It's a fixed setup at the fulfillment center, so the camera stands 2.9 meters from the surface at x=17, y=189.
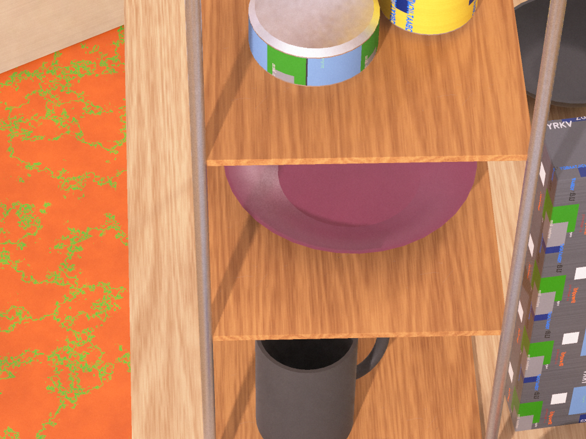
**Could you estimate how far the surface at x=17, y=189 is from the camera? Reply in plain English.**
Based on your figure, 2.9 meters.

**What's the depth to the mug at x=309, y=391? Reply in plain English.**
1.57 meters.

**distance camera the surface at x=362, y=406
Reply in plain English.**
1.67 meters.

